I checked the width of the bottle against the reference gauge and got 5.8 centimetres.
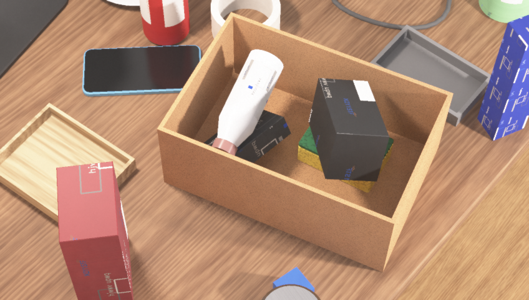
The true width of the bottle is 5.8 centimetres.
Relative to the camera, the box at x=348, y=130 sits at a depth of 154.4 centimetres.
